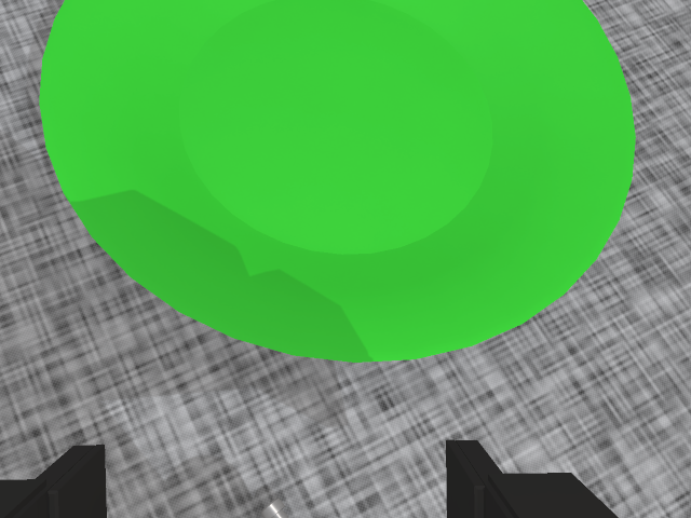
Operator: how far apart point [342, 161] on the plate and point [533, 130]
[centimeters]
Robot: 6.6 cm.
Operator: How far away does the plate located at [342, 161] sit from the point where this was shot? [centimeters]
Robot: 24.9 cm.
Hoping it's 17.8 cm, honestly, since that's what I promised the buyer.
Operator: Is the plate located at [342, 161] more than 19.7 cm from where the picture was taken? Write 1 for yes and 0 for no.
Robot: 1
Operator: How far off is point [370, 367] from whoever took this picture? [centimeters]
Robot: 22.5 cm.
